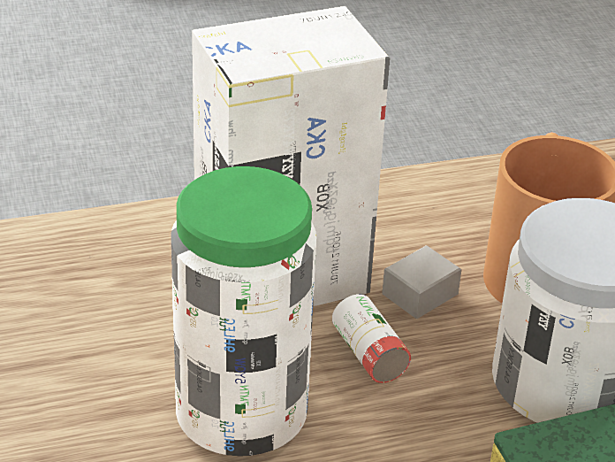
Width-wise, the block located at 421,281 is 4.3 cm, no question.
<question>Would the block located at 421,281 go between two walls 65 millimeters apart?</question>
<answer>Yep</answer>
